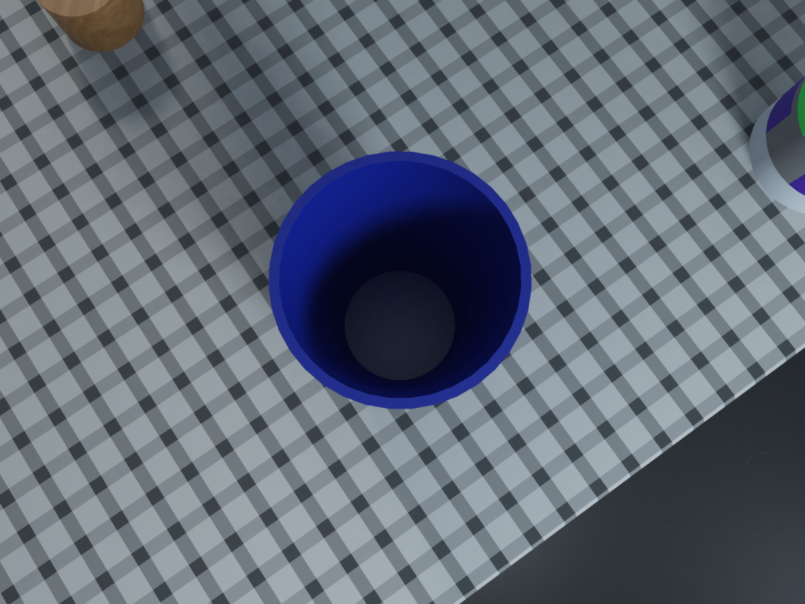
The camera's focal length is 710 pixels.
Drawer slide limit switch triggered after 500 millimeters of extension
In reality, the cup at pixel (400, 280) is 75 millimeters wide.
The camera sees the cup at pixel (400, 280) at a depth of 304 millimeters.
